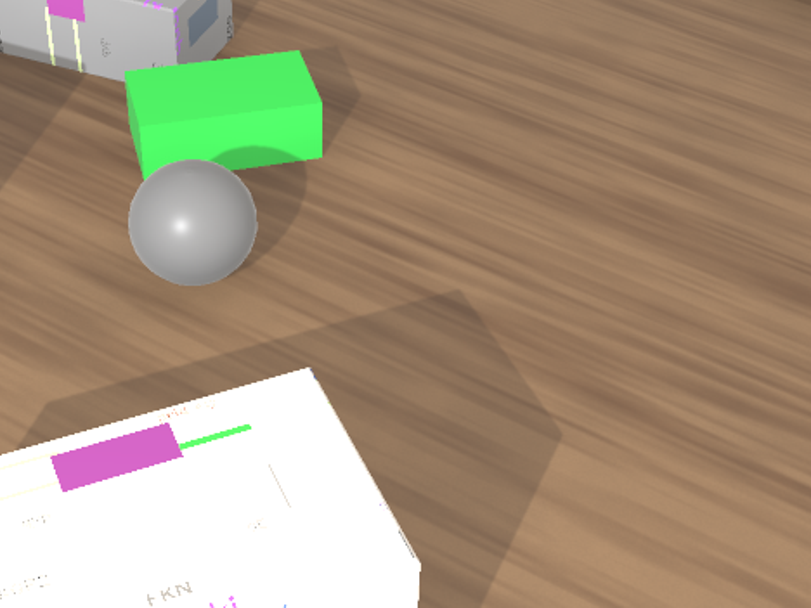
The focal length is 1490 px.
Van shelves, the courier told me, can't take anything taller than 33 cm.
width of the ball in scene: 4 cm
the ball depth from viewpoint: 45 cm
